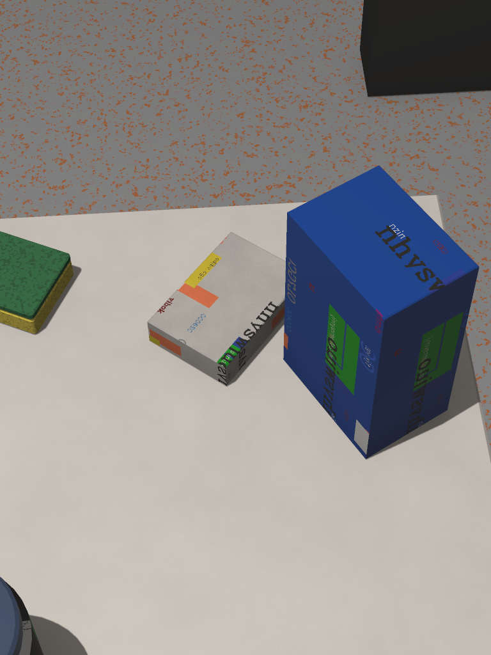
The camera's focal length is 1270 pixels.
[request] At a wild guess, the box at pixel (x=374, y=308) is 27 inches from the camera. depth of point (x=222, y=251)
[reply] 35.7 inches
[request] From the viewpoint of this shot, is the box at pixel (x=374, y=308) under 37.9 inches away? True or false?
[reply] true
